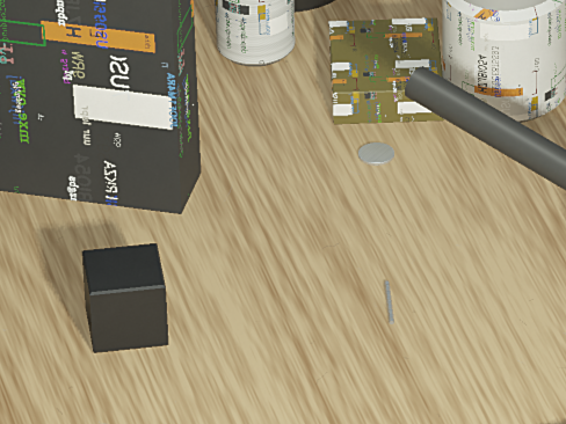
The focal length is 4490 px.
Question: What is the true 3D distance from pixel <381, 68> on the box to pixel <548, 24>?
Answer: 0.12 m

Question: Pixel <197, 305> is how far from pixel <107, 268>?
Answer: 0.07 m

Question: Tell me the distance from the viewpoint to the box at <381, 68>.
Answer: 2.97 m

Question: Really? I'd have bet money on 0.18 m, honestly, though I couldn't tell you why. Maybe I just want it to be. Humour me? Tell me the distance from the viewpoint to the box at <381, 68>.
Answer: 2.97 m

